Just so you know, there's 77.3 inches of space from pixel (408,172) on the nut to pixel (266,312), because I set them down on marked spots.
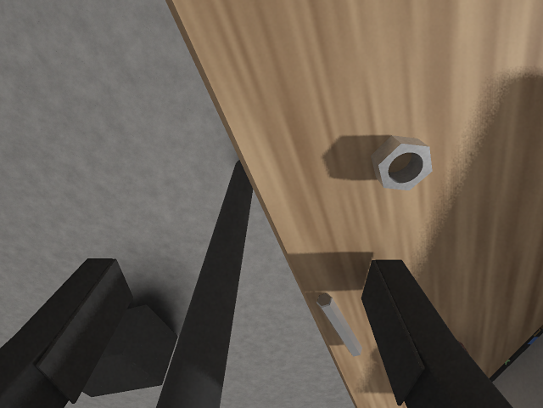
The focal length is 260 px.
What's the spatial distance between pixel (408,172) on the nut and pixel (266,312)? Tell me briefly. The answer is 77.3 inches.
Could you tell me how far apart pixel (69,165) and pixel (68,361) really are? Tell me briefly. Straight line: 60.1 inches.
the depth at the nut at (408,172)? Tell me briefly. It's 3.4 inches away.
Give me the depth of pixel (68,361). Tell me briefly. The depth is 3.2 inches.
